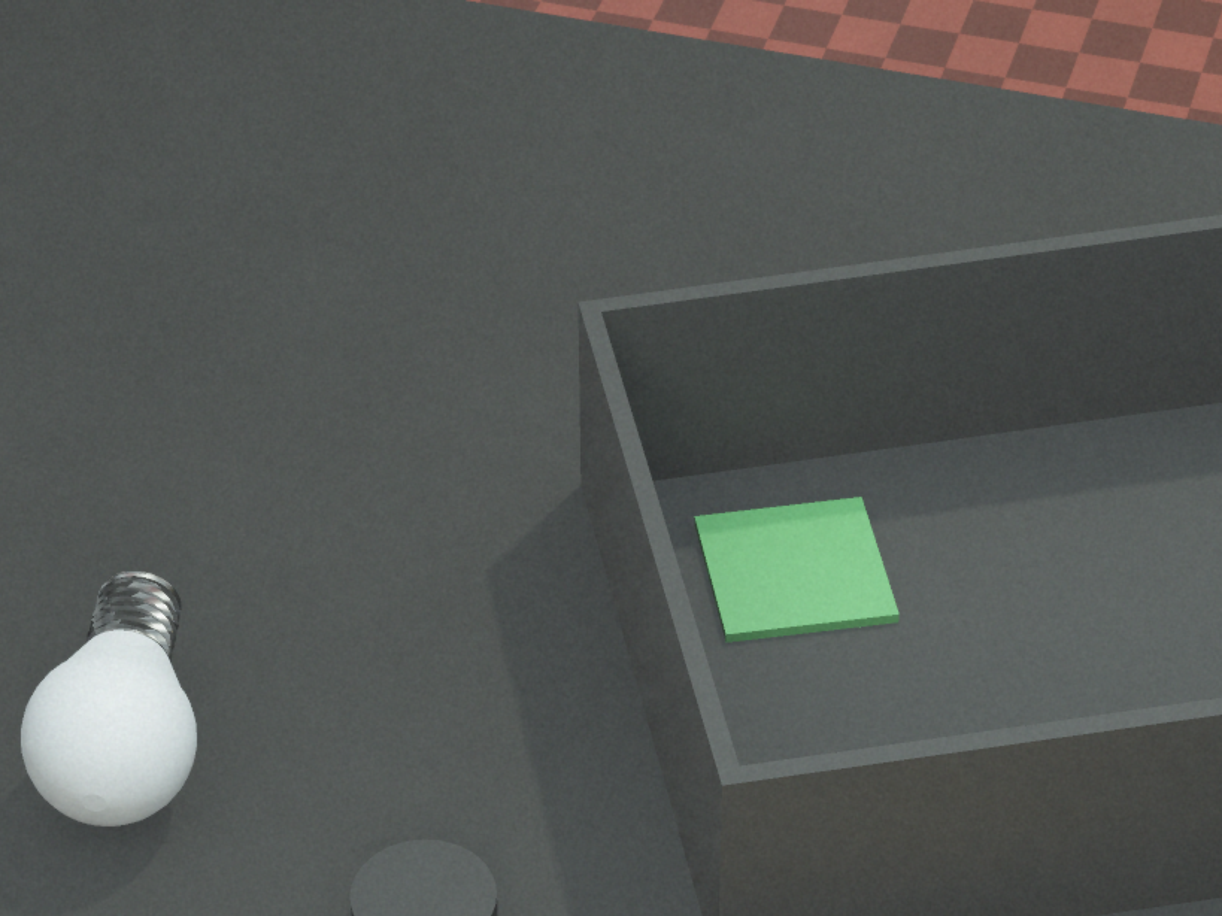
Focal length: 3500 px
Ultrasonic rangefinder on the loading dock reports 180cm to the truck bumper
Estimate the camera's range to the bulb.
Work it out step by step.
Physical size ~ 4.4 cm
Edge pixels: (62, 664), (194, 748)
Size in the image = sqrt((194 - 62)**2 + (748 - 664)**2) = 156 px
Depth = focal length * physical size / size in the image = 3500 * 4.4 / 156 = 98.7 cm
